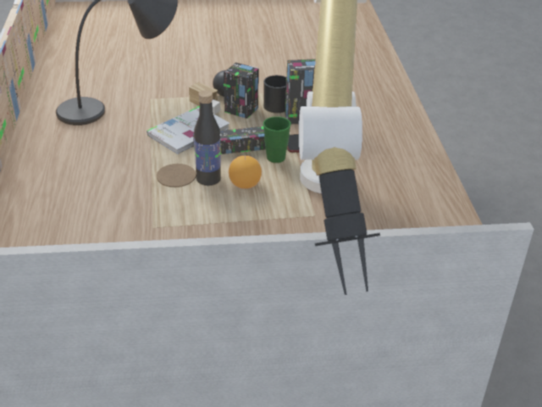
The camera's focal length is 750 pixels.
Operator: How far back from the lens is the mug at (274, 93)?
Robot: around 2.02 meters
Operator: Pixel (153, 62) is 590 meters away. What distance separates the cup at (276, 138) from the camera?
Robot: around 1.81 meters
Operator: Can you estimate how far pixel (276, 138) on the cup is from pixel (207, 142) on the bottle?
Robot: around 0.19 meters
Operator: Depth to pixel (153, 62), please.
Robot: It looks closer to 2.28 meters, so I'd double-check that 590 meters.
